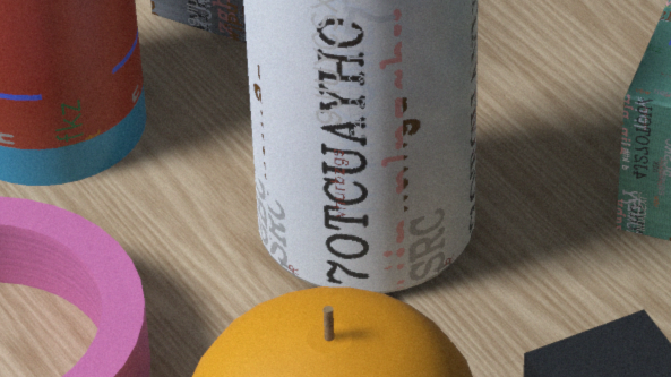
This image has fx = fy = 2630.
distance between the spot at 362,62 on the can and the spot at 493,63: 15 centimetres
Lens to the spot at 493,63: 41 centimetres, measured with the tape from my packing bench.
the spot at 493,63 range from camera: 41 centimetres
